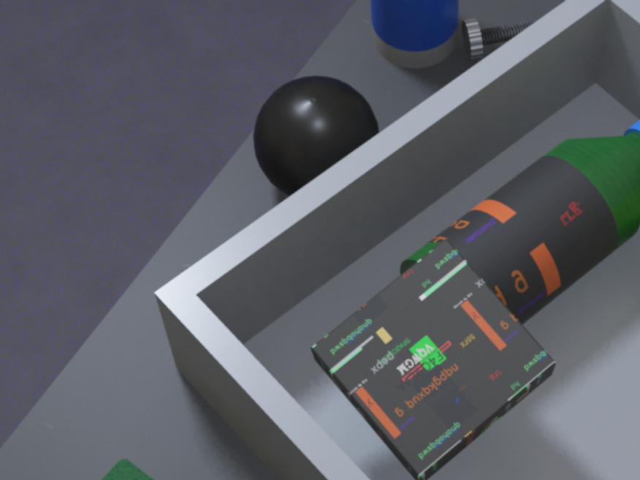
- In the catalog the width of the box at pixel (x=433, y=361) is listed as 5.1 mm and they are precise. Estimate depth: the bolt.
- Looks like 888 mm.
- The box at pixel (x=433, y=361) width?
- That 5.1 mm doesn't fit this picture. I'd estimate 82 mm.
